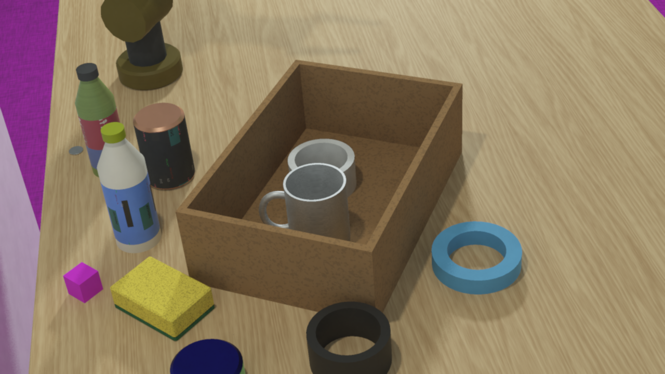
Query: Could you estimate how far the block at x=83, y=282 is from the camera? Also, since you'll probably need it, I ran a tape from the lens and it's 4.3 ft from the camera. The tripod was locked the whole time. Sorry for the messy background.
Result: No need to estimate: it's 4.3 ft.
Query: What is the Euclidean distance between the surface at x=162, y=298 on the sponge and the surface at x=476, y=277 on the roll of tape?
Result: 1.3 ft
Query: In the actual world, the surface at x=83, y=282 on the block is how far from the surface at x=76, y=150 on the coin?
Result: Straight line: 1.1 ft.
